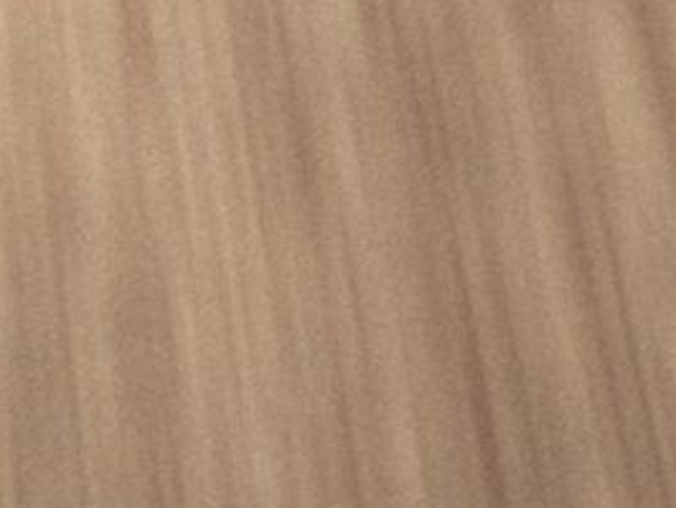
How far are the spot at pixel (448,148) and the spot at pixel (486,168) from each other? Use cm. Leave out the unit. 0.5
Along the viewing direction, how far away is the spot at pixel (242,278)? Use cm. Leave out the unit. 17.3
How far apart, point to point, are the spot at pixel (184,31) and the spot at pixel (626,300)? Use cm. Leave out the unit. 6.3
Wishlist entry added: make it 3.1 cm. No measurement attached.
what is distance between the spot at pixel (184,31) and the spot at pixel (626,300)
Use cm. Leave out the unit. 6.3
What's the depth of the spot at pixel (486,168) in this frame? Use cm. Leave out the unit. 17.5
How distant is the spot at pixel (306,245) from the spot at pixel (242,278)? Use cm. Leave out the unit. 0.8
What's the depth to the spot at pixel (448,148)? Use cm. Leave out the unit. 17.5
